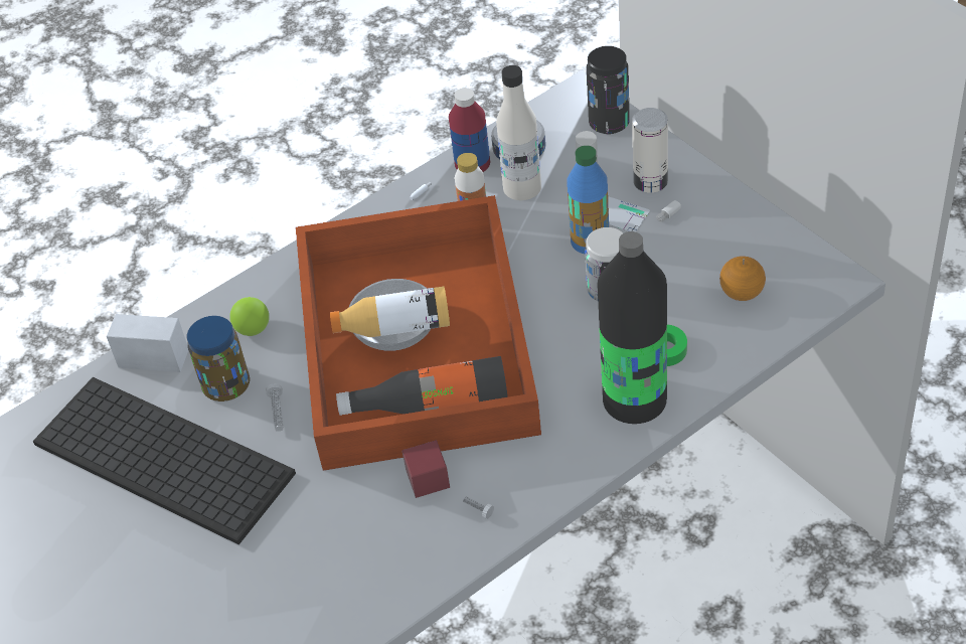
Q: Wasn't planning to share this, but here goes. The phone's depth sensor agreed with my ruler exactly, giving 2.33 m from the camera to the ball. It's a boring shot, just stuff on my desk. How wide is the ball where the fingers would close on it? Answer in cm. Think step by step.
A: Distance: about 233.0 cm, as given
Edges: (233, 324), (266, 308)
Size in pixels = sqrt((266 - 233)^2 + (324 - 308)^2) = 37 px
Focal length: about 1620 px
Physical size = distance * size in pixels / focal length = 233.0 * 37 / 1620 = 5.3 cm
